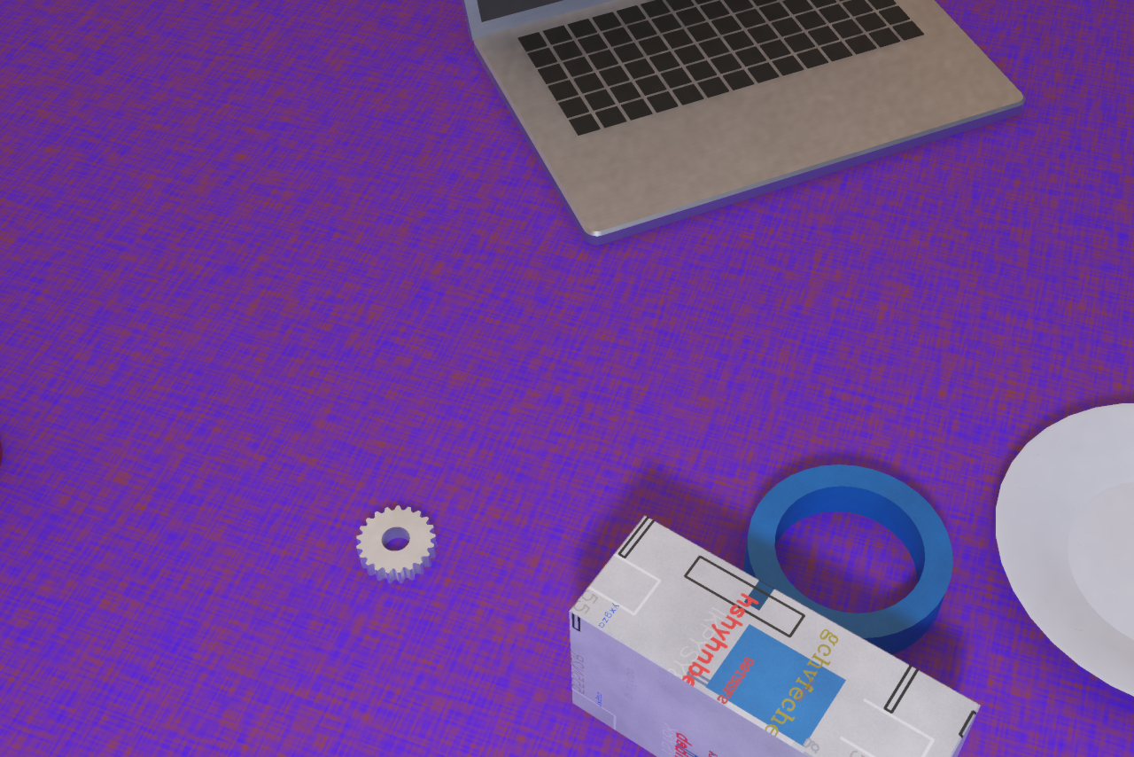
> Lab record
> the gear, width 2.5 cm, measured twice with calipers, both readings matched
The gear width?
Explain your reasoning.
Physical span = 2.5 cm, as given
Answer: 2.5 cm
